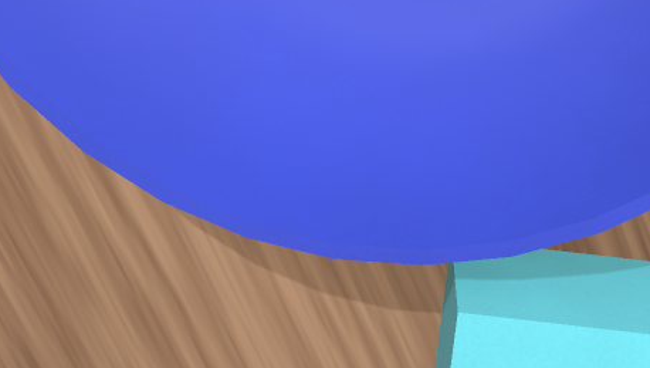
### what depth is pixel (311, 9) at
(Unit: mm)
171

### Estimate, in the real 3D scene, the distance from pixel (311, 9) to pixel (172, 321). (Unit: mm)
83

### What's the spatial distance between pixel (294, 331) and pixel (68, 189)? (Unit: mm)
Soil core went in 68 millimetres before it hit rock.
63

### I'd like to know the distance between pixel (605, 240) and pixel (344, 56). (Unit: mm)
74

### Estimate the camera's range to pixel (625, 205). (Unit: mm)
134

